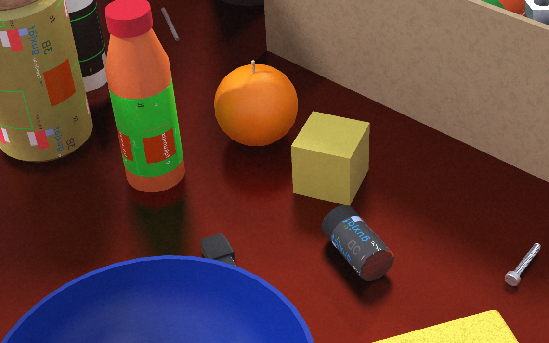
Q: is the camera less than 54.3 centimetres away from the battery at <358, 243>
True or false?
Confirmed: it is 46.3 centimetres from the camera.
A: true
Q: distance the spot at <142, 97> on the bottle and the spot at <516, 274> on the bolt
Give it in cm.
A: 21.7 centimetres
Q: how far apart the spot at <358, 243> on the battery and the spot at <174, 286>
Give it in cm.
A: 9.9 centimetres
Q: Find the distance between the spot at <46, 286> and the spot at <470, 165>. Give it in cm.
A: 25.3 centimetres
